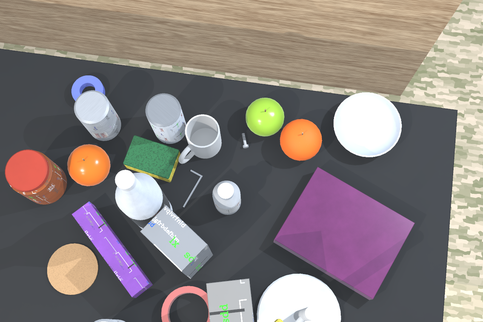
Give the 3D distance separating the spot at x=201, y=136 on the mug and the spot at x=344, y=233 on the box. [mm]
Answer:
343
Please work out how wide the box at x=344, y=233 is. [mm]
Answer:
211
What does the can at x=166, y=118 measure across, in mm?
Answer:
63
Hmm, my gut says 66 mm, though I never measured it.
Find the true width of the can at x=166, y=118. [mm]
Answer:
63
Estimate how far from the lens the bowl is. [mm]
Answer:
1310
